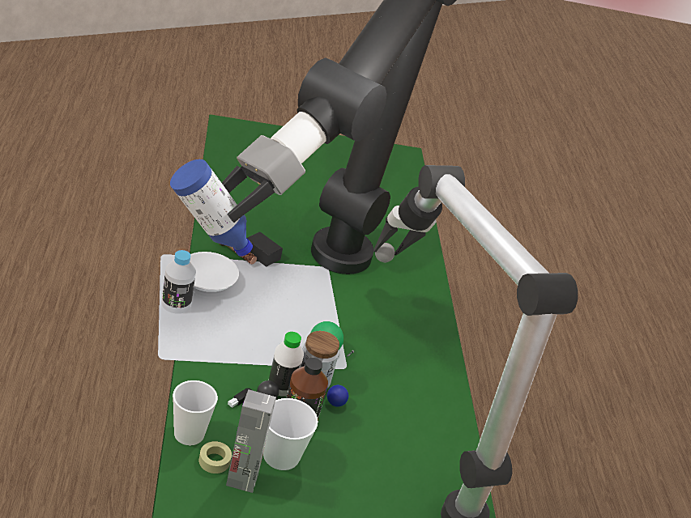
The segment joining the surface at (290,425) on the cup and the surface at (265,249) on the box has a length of 0.5 m.
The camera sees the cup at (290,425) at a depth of 1.65 m.
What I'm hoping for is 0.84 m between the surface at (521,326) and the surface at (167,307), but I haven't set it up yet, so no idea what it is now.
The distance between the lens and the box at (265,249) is 2.04 m.
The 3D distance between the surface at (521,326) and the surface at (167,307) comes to 0.77 m.
